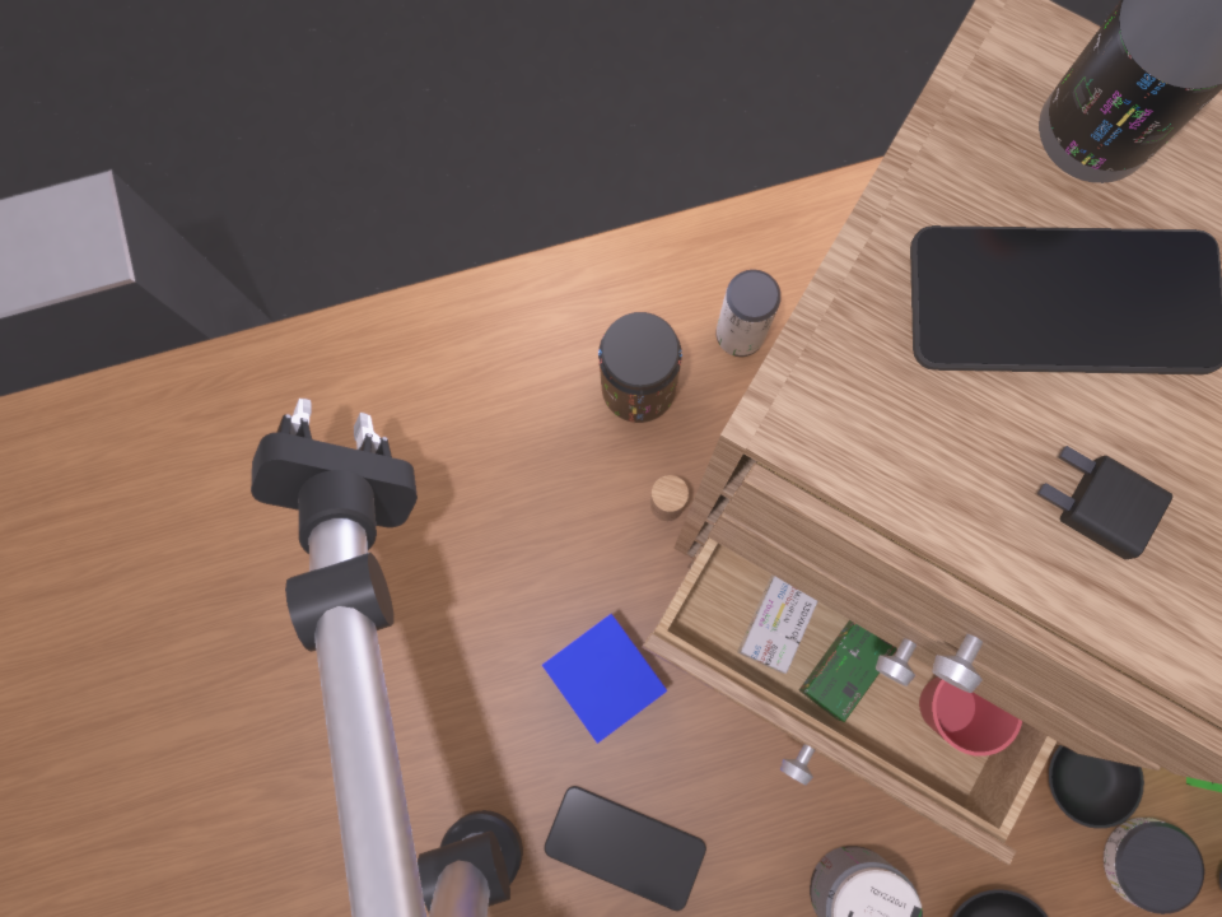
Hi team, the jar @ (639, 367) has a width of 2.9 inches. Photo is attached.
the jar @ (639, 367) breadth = 2.9 inches
